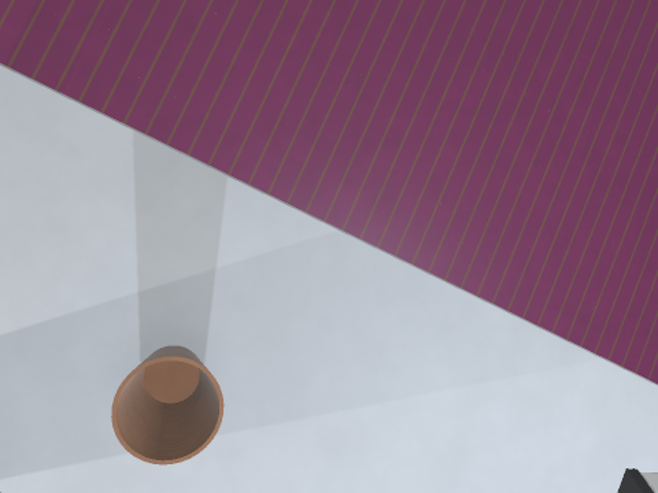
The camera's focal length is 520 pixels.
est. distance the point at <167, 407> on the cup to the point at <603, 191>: 152.3 centimetres.
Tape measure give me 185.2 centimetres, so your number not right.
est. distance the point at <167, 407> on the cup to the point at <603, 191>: 185.2 centimetres.
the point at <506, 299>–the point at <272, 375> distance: 141 centimetres.
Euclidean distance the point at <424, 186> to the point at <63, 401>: 139 centimetres.
